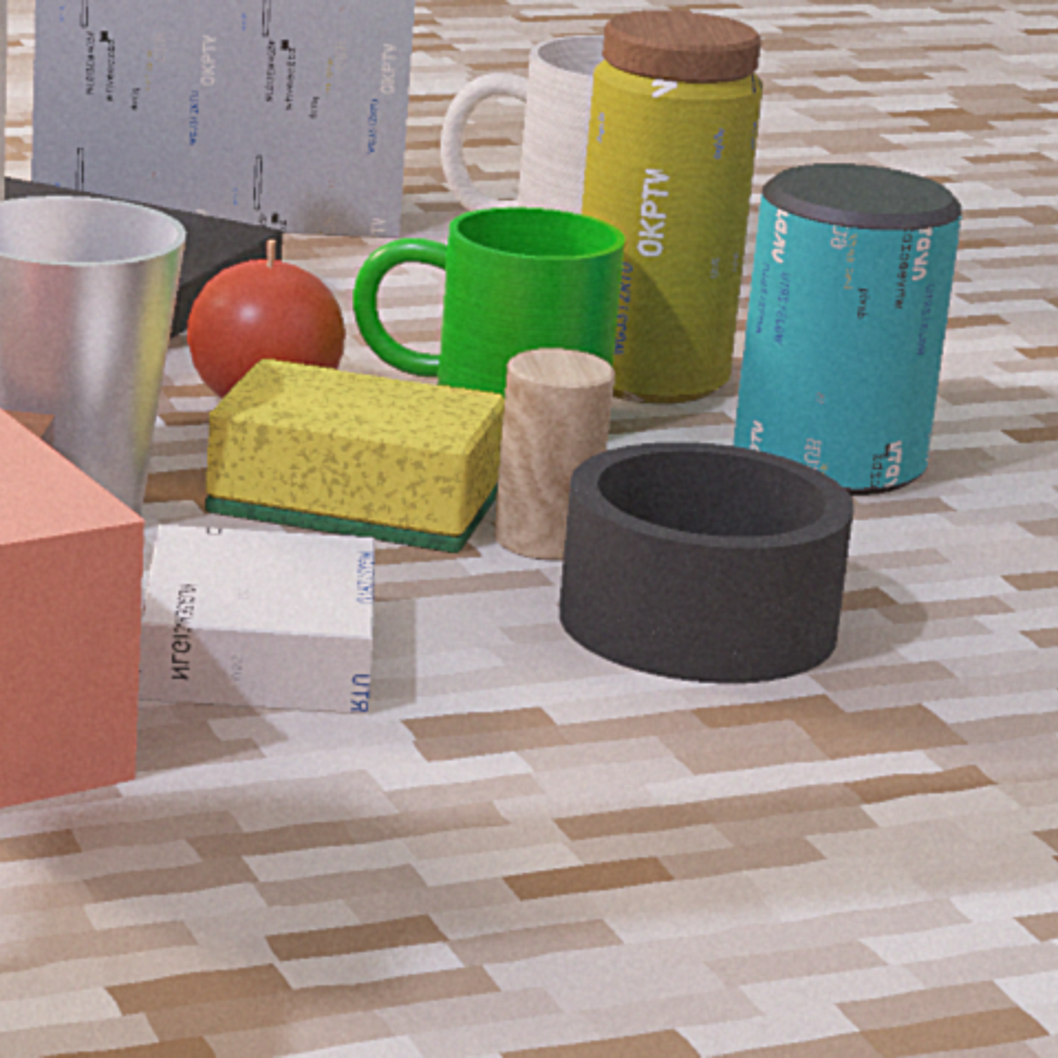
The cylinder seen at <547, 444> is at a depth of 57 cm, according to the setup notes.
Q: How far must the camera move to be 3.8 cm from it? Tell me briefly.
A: That would be 53.2 cm.
